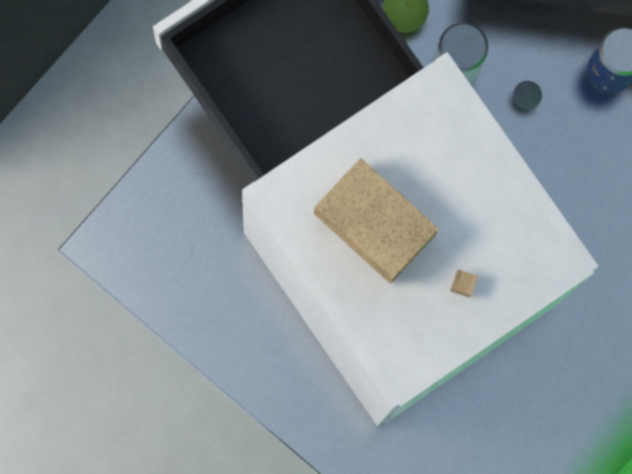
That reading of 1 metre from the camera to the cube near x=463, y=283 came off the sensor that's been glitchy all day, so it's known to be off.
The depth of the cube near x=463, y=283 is 2.7 metres.
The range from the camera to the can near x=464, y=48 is 3 metres.
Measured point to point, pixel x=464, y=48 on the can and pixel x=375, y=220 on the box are 0.4 metres apart.
